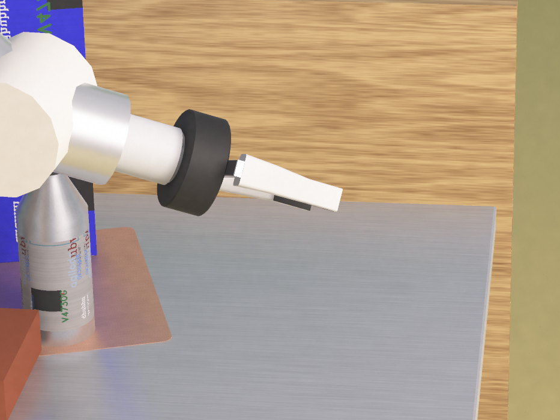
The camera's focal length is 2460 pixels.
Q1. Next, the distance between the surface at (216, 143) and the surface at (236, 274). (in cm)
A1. Around 53 centimeters, point to point.

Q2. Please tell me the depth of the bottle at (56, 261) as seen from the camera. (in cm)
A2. Estimated at 210 centimeters.

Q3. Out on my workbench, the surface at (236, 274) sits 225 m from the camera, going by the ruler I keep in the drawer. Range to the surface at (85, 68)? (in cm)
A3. 173 centimeters or so.

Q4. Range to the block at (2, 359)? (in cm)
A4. I'd estimate 203 centimeters.

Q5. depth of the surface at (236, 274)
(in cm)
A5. That 225 m doesn't fit this picture. I'd estimate 225 centimeters.

